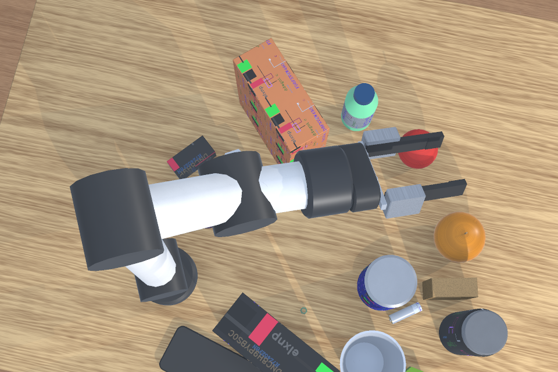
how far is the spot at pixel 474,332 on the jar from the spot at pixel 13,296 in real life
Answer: Around 68.4 cm
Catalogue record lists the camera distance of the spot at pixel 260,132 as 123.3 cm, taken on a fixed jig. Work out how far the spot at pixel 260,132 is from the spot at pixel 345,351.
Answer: Around 37.8 cm
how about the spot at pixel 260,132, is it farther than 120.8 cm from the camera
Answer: Yes
